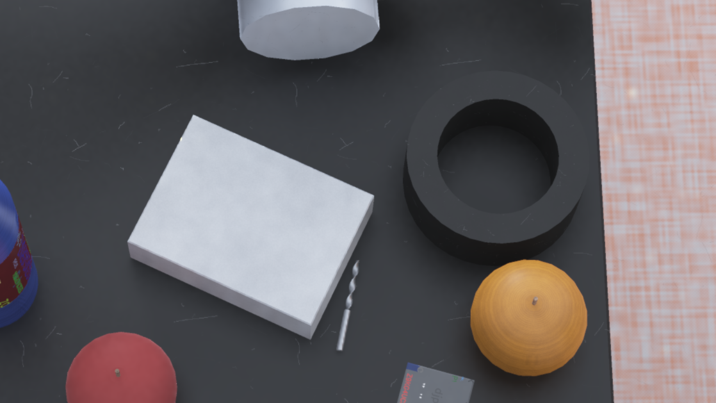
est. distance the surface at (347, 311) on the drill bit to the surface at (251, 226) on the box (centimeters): 8
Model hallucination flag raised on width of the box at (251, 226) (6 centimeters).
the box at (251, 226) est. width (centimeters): 13
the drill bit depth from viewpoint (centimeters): 146
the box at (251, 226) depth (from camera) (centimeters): 145
